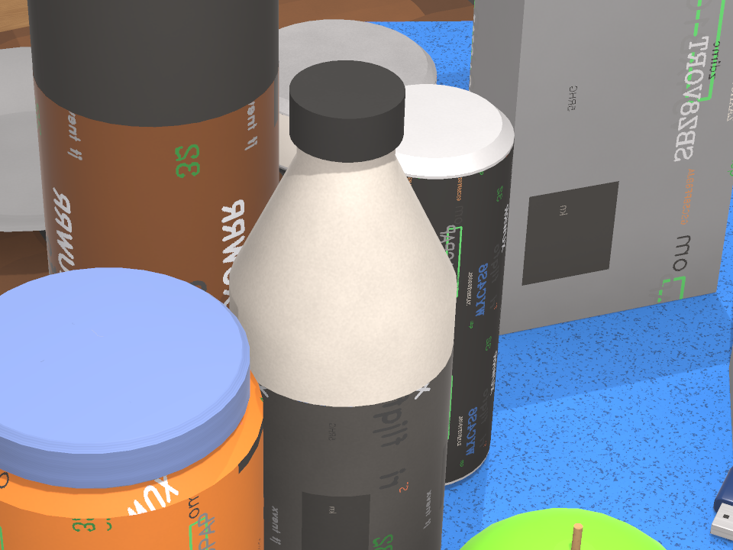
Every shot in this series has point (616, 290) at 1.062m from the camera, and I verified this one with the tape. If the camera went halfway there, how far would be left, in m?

0.531m

